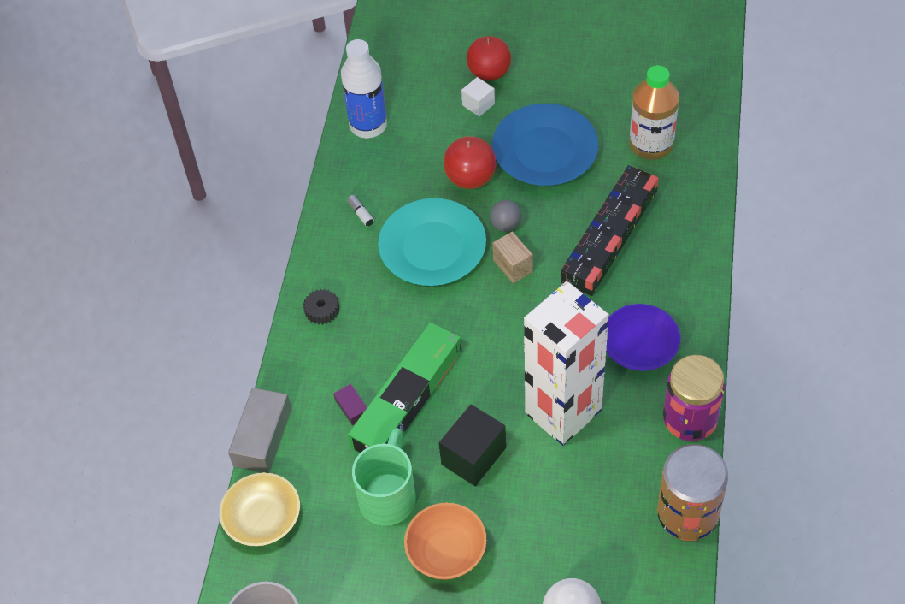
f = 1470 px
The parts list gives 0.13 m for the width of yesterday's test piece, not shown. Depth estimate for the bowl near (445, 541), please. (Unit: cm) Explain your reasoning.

Actual size ≈ 9.2 cm
Opposite edges: (417, 569), (473, 512)
Size in the image = √((473 - 417)² + (569 - 512)²) = 80 px
Depth = focal length × actual size / size in the image = 1470 × 9.2 / 80 = 169.0 cm
